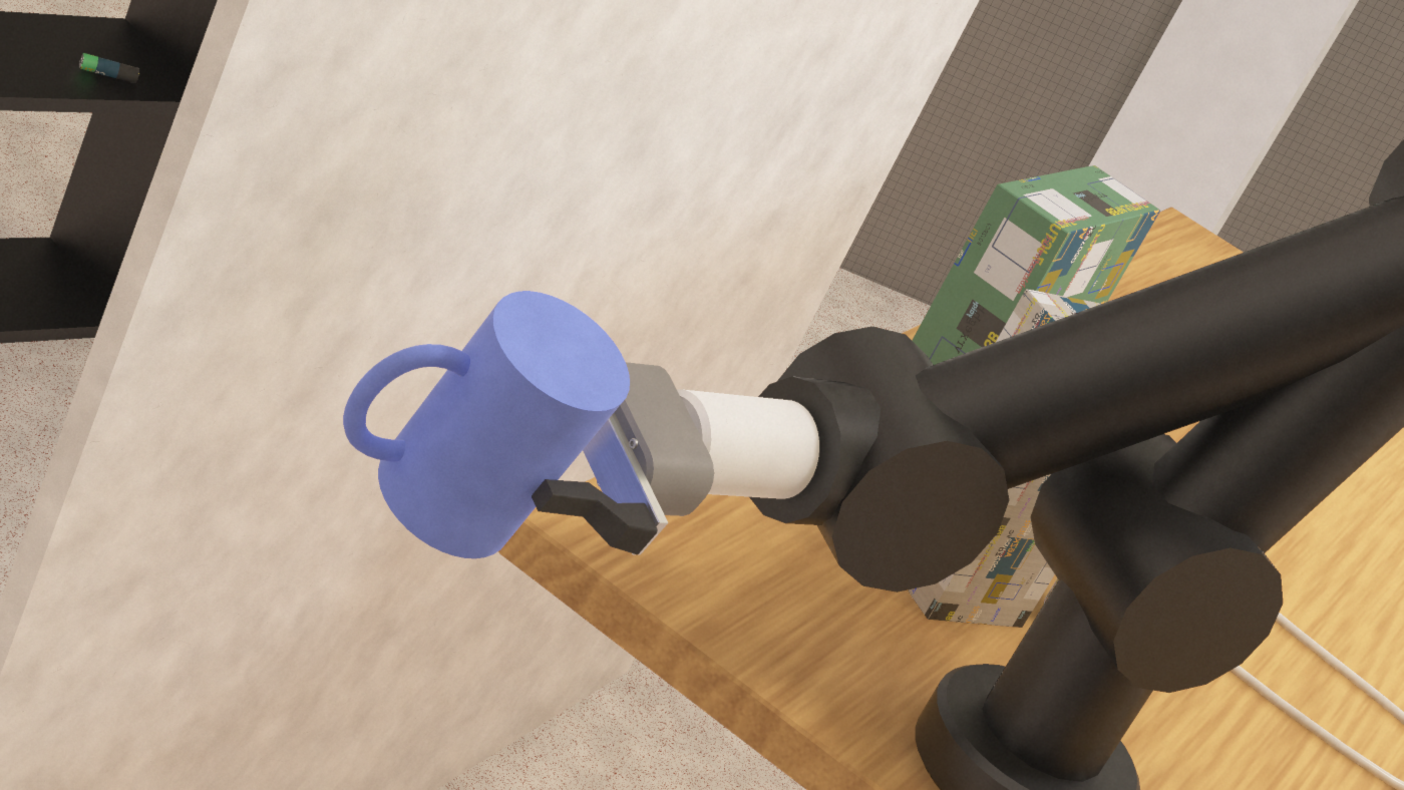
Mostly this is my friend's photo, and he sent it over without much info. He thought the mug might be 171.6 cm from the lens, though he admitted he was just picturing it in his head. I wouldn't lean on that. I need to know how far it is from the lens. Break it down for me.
Actual size ≈ 12.1 cm
Edges: (392, 510), (564, 302)
Apparent size = √((564 - 392)² + (510 - 302)²) = 270 px
Focal length ≈ 2360 px
Depth = focal length × actual size / apparent size = 2360 × 12.1 / 270 = 105.8 cm
